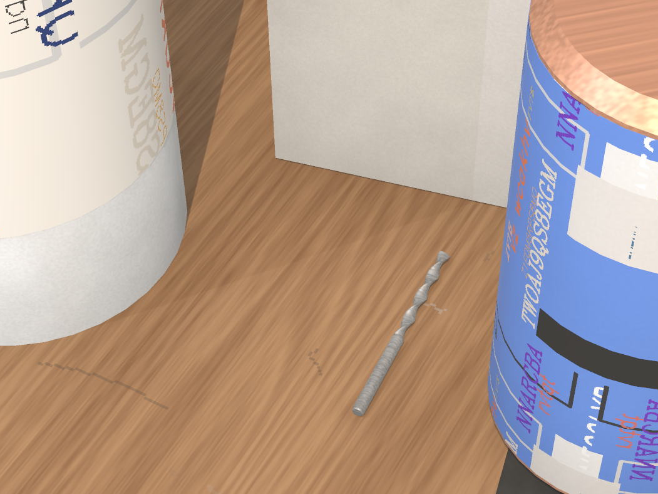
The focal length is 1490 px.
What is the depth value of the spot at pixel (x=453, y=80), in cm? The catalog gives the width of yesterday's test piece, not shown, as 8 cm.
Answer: approximately 37.9 cm
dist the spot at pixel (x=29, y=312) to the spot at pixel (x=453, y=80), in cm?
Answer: approximately 12.2 cm
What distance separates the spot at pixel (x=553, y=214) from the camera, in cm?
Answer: approximately 28.5 cm
